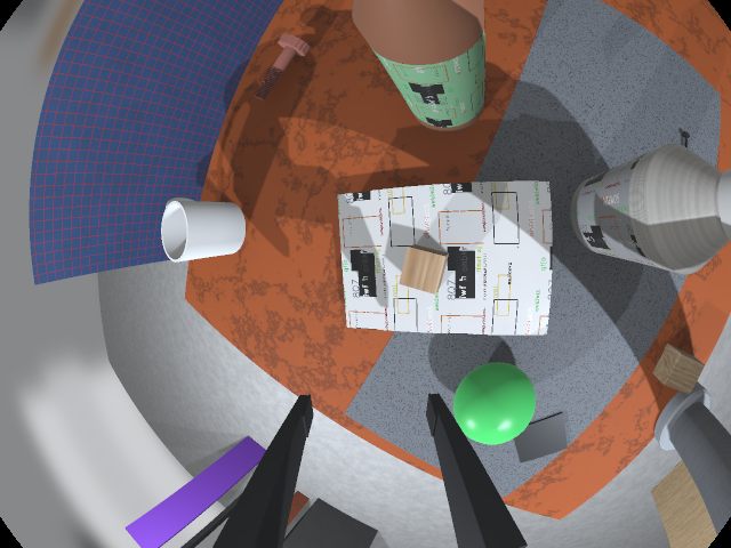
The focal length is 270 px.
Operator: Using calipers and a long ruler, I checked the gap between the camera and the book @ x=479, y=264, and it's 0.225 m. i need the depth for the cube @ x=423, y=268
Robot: The camera is 0.213 m from the cube @ x=423, y=268.
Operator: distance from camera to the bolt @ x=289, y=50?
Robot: 0.269 m from the camera.
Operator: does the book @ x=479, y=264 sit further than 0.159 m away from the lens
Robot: yes
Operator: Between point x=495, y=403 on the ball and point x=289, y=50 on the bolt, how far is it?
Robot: Straight line: 0.466 m.
